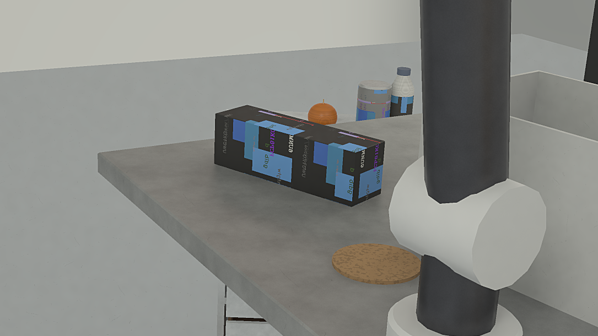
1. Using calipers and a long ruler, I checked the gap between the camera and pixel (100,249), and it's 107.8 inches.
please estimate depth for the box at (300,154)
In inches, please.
40.6
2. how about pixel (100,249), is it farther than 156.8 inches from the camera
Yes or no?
no
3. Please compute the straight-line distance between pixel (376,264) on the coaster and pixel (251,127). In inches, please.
10.6
